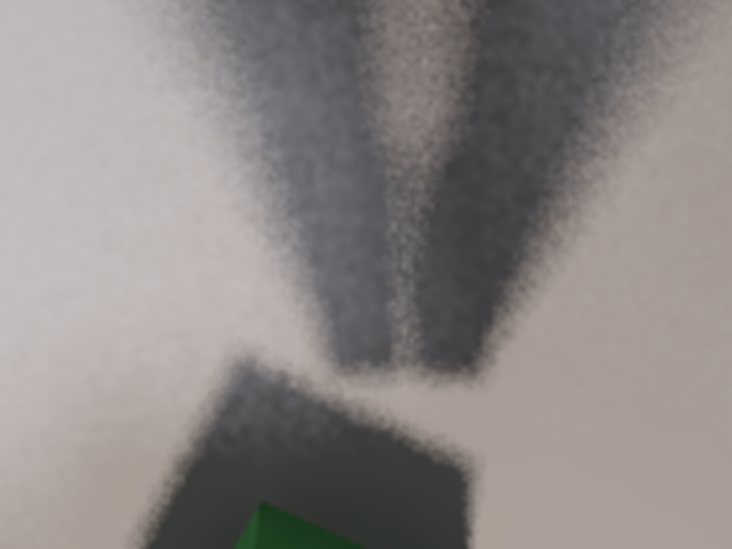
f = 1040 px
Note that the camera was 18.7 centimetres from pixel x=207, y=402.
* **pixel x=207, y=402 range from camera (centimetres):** 18.7
